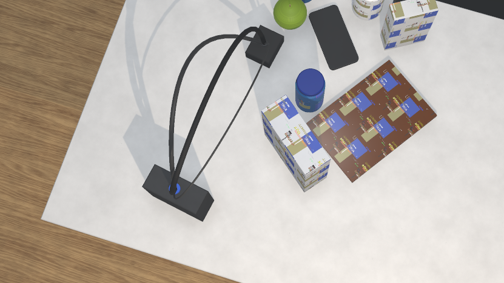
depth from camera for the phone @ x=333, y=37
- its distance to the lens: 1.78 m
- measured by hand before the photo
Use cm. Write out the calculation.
Depth = 178.0 cm, as given
Answer: 178.0 cm
